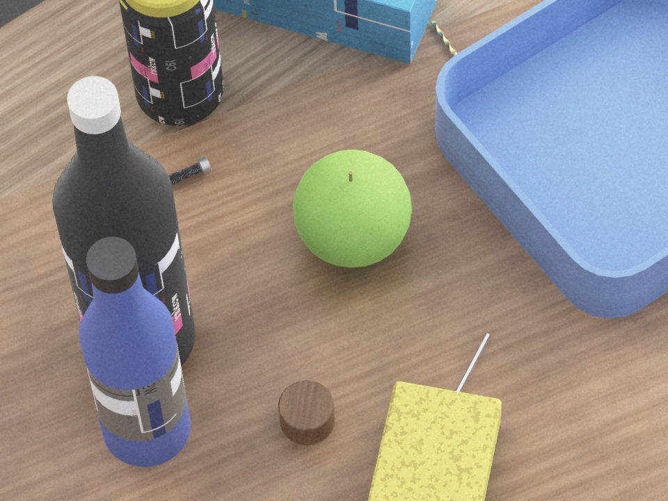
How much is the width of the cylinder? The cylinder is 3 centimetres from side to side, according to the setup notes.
3 centimetres

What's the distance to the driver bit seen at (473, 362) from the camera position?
148 centimetres

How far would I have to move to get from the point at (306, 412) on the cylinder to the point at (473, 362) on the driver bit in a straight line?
10 centimetres

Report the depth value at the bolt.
154 centimetres

